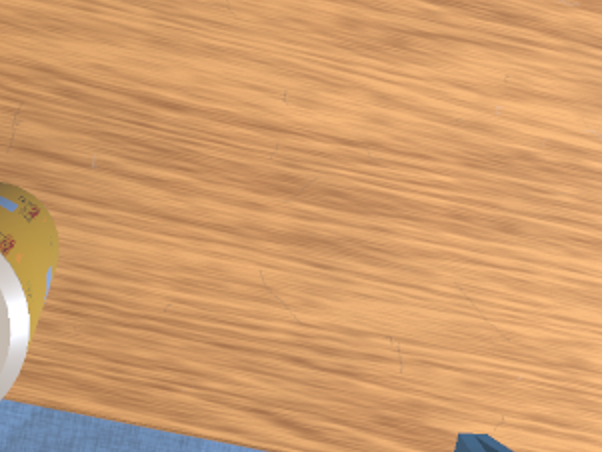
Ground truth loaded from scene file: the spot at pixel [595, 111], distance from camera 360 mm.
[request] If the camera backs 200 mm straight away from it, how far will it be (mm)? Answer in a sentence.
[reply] Going by the figure you gave, it's 560 mm.
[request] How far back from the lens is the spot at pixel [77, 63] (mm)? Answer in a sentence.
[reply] It's 304 mm away.
